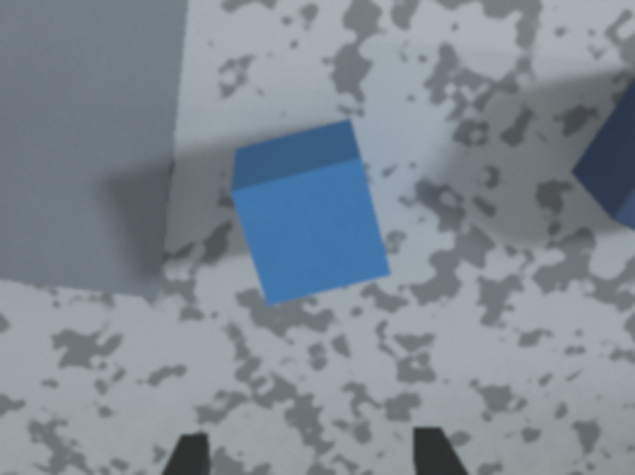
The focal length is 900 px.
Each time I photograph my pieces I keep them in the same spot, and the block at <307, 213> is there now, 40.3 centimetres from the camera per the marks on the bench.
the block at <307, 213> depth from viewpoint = 40.3 centimetres
